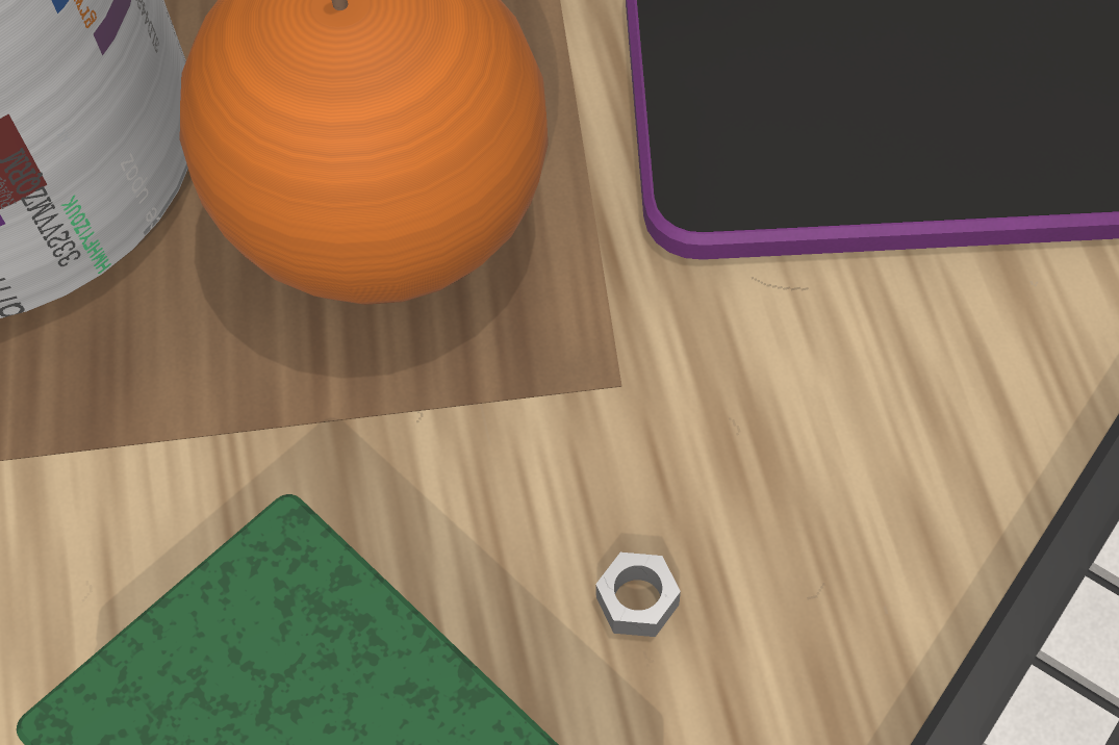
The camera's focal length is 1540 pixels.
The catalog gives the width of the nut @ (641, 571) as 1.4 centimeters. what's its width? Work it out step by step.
Real size = 1.4 cm (as stated)
There's nothing to calculate: the width is 1.4 cm.
